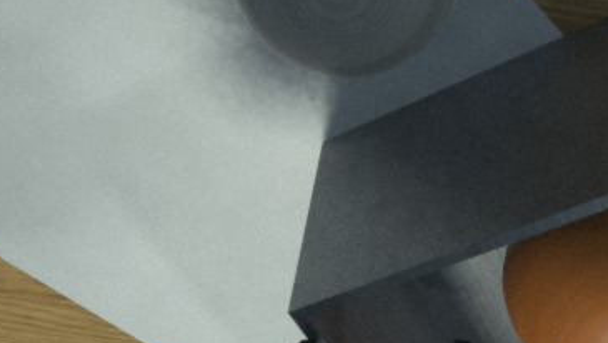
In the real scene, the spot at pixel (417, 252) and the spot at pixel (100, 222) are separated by 14.4 centimeters, point to point.
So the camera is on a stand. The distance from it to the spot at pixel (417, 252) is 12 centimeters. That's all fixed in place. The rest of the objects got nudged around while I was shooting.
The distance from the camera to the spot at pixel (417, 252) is 12 centimeters.
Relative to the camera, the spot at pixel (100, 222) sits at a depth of 22.7 centimeters.
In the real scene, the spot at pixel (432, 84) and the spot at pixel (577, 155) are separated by 7.1 centimeters, point to point.
